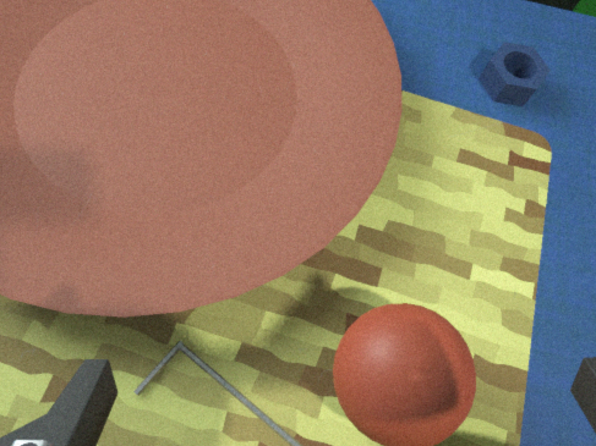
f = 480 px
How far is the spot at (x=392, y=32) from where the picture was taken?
305 millimeters

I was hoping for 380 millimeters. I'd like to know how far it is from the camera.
305 millimeters

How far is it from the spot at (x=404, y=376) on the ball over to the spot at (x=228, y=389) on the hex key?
83 millimeters

